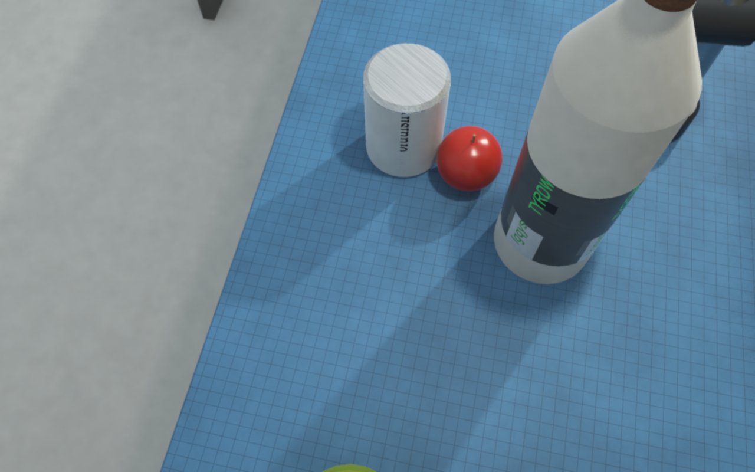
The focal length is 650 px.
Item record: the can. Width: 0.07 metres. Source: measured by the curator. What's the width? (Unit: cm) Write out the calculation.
Physical size = 7.0 cm (your figure)
There's nothing to calculate: the width is 7.0 cm.
